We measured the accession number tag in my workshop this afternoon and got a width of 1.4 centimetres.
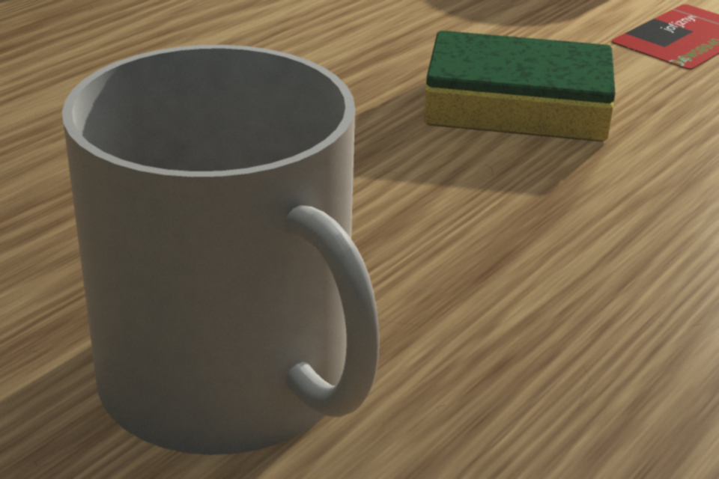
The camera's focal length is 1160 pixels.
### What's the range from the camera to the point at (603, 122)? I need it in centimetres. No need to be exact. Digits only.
57

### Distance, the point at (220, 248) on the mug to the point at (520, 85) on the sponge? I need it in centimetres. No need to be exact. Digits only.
27

